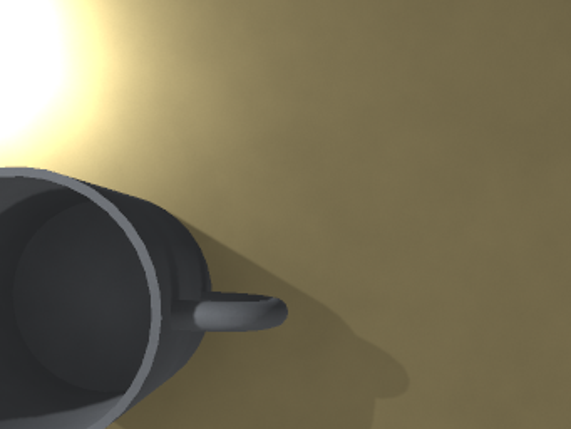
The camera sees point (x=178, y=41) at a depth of 29.5 cm.
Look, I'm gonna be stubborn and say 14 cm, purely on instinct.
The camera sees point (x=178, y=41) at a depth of 29.5 cm.
